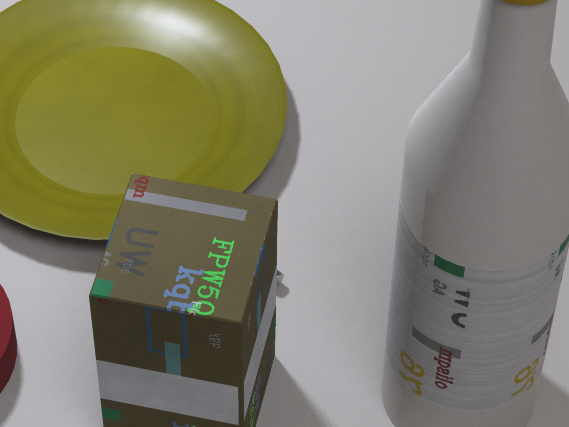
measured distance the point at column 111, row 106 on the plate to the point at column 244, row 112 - 0.075 m
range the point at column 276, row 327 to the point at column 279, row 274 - 0.028 m
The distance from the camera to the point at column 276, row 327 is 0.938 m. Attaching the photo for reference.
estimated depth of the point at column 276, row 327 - 0.938 m
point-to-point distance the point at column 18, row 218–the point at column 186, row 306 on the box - 0.189 m
